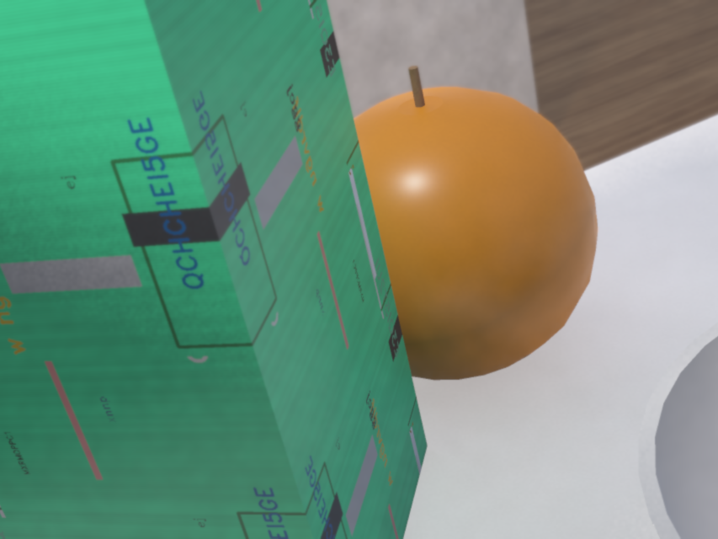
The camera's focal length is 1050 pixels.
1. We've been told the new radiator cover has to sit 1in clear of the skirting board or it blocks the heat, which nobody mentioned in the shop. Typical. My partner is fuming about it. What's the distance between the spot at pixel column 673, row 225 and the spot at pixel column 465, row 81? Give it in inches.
57.7in
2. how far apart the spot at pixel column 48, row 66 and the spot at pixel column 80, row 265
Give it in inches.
1.3in
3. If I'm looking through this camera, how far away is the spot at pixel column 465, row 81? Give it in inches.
69.5in
